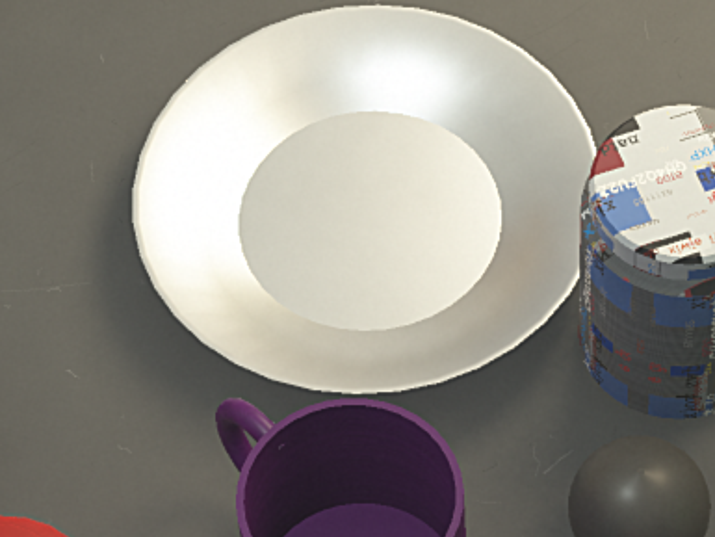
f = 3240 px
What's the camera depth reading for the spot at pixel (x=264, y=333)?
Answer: Roughly 1.36 m
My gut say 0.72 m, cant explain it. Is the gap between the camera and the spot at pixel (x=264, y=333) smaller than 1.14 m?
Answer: No
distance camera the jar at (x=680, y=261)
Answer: Roughly 1.24 m
